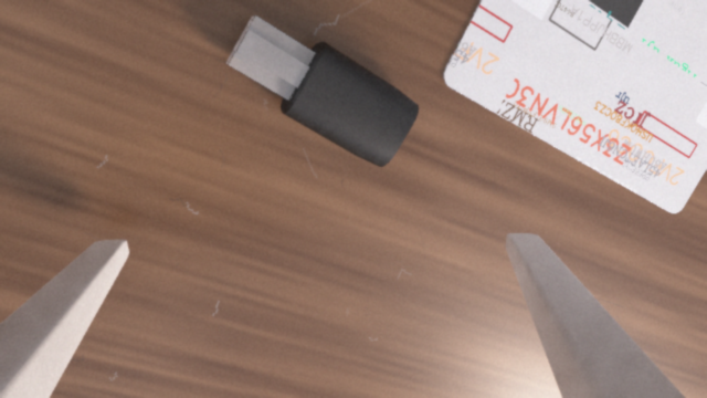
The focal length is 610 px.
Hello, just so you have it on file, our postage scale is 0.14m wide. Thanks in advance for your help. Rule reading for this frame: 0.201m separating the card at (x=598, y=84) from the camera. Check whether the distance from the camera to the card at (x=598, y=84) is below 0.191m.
no
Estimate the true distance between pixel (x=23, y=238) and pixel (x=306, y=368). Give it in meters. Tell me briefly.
Straight line: 0.096m.
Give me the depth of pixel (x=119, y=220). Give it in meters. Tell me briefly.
0.176m from the camera.
